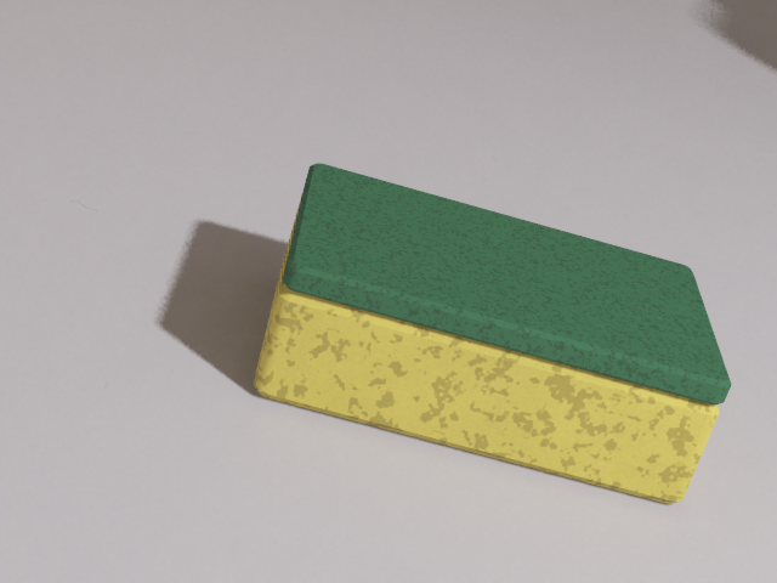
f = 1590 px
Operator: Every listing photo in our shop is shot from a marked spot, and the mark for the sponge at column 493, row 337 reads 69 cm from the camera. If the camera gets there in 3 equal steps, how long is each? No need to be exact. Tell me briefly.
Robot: It works out to 23 cm.
